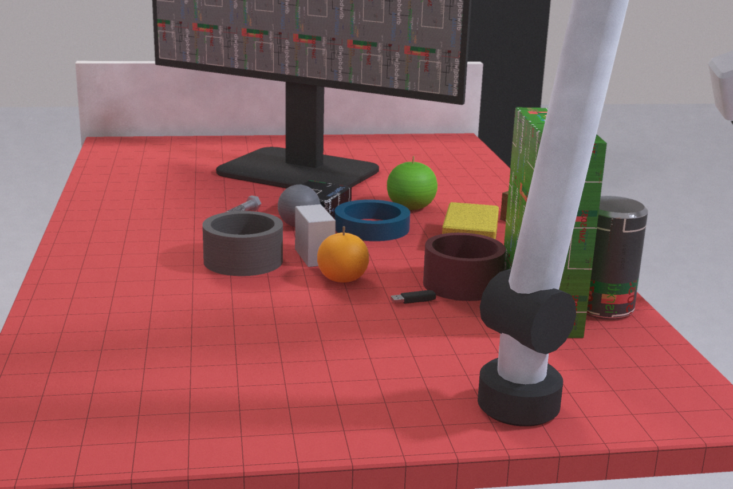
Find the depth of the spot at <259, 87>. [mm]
about 1741 millimeters
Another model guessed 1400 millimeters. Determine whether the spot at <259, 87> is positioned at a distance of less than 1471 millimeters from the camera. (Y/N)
N
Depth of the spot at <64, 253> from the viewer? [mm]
about 1193 millimeters
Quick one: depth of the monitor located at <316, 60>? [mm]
about 1468 millimeters
